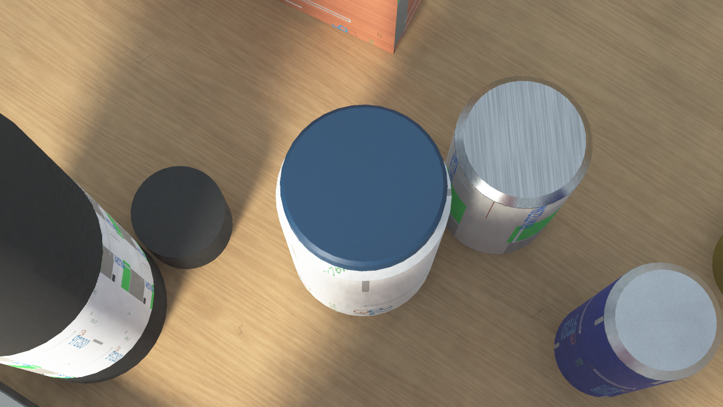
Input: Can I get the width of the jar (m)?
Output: 0.08 meters.
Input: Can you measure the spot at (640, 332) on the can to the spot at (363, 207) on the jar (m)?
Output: 0.13 meters.
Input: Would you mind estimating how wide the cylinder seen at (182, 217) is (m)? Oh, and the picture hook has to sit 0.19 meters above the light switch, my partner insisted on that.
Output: 0.06 meters.
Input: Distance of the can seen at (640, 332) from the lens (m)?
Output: 0.47 meters.
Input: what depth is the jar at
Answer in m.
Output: 0.47 meters.
